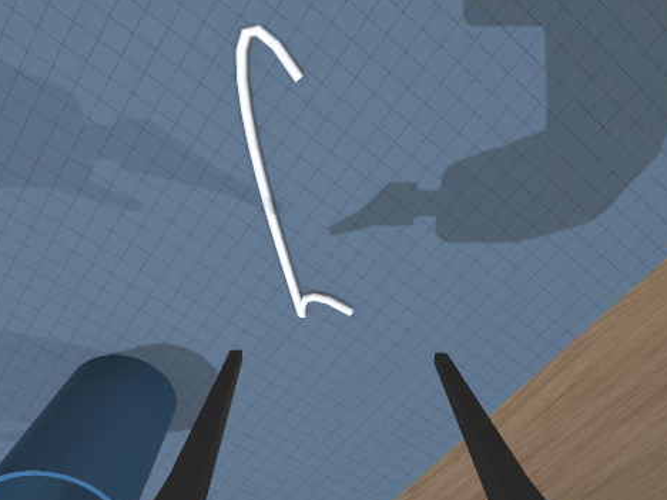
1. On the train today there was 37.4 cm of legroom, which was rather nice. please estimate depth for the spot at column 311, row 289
It's 26.1 cm away.
